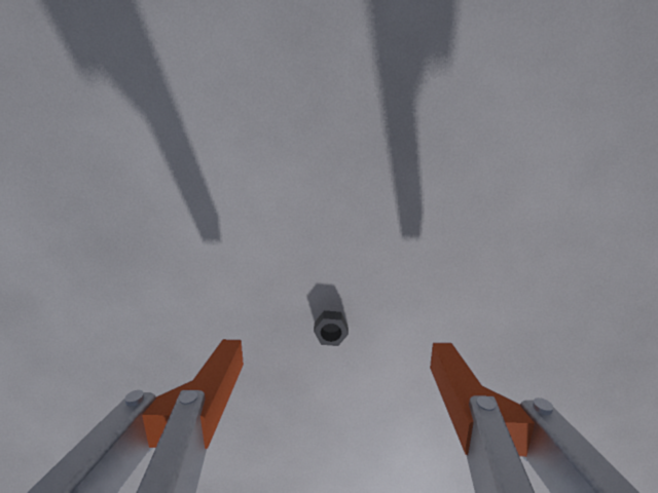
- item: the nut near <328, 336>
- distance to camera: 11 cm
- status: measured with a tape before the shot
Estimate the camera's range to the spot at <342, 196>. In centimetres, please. 10
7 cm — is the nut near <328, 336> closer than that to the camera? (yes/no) no
